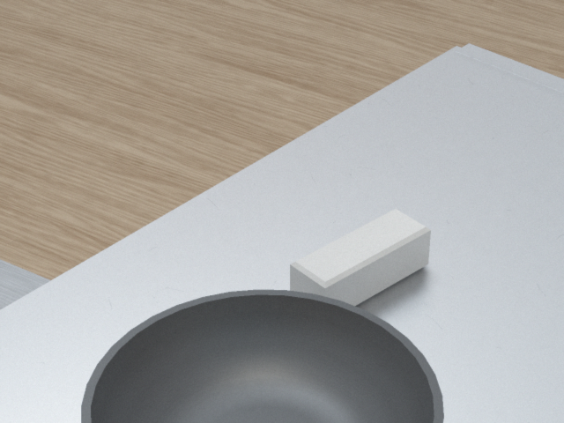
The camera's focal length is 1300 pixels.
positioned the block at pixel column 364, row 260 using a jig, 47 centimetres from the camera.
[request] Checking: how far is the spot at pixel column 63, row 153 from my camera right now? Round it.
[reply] 260 centimetres
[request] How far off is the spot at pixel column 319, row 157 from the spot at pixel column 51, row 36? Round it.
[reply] 255 centimetres
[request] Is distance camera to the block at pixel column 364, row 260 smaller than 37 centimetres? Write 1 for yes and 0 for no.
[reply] 0
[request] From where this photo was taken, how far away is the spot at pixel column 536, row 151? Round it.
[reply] 57 centimetres
